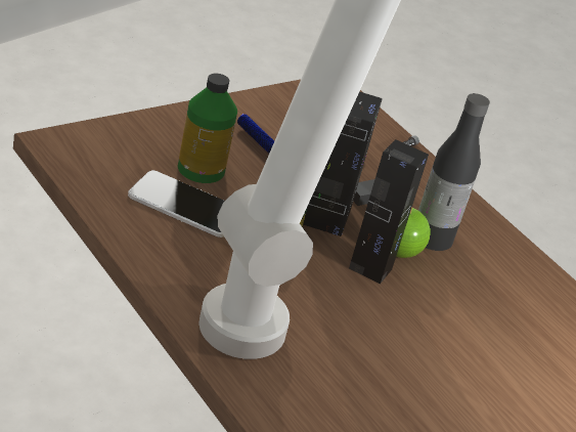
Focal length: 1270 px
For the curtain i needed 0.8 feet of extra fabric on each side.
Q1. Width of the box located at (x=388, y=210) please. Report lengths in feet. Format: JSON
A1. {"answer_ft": 0.2}

